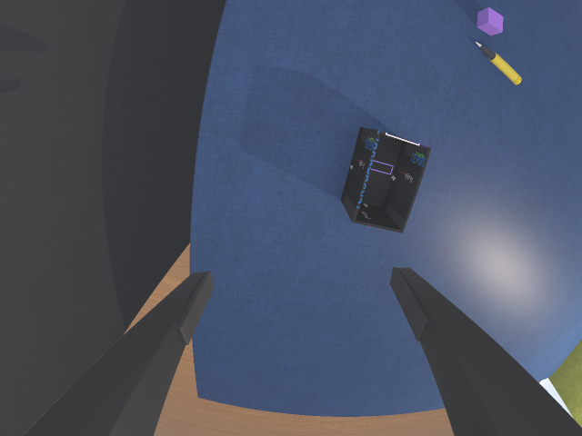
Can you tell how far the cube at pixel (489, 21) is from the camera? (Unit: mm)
195
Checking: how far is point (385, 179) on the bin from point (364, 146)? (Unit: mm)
70
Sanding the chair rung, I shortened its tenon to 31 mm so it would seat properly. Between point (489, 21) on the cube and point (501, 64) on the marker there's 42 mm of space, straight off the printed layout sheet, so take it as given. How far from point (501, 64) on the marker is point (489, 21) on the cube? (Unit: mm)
42
